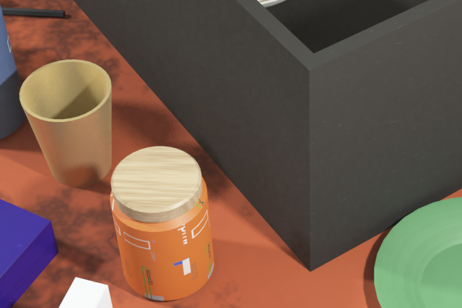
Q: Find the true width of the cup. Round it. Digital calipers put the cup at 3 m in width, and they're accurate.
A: About 3 in, going by the photo. Is 3 m a typo?
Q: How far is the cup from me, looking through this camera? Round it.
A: about 37 in
